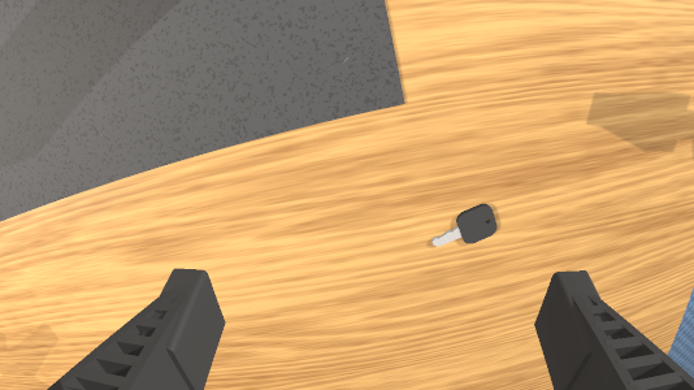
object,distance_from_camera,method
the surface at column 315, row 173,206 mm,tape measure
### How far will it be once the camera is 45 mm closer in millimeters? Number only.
161

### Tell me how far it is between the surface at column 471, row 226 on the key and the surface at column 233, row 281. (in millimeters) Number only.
138

